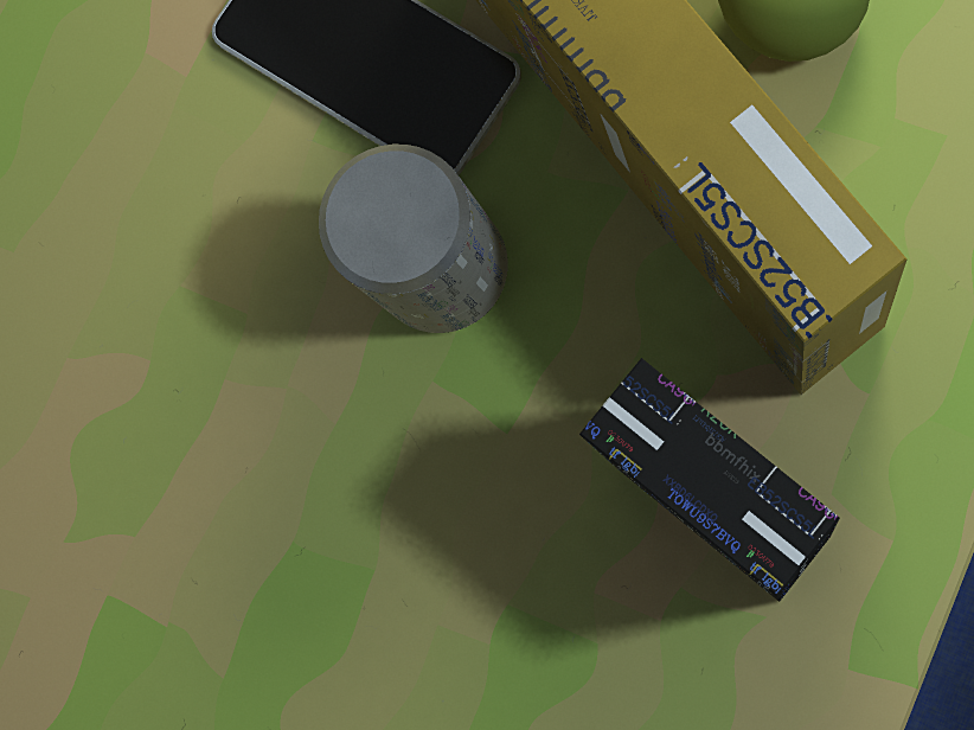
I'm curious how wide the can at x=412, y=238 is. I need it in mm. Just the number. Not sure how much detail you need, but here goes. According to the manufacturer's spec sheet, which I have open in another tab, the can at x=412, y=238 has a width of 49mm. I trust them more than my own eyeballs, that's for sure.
49
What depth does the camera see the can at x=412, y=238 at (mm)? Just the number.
636
